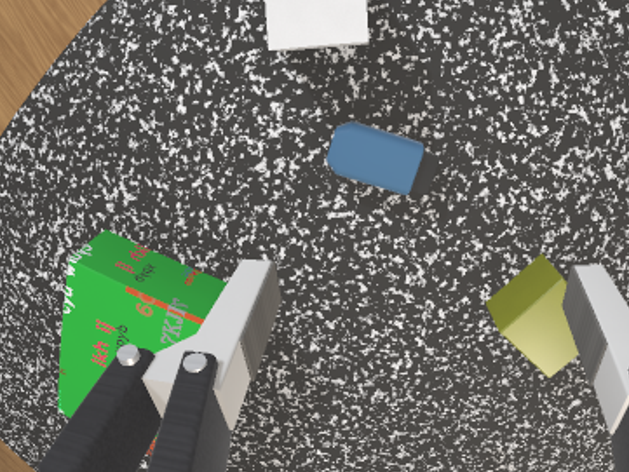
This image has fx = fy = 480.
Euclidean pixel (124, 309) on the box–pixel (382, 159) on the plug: 5.5 in
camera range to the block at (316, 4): 6.7 in
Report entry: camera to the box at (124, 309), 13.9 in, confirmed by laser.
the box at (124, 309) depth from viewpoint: 13.9 in
